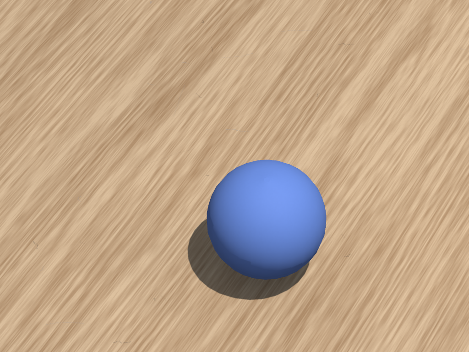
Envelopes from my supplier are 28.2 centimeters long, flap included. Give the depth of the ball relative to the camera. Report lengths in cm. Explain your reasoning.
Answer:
Actual span: about 4.6 cm
Edges: (222, 179), (310, 259)
Span in the image = sqrt((310 - 222)^2 + (259 - 179)^2) = 119 px
Focal length: about 1570 px
Distance from the camera = focal length * actual span / span in the image = 1570 * 4.6 / 119 = 60.7 cm
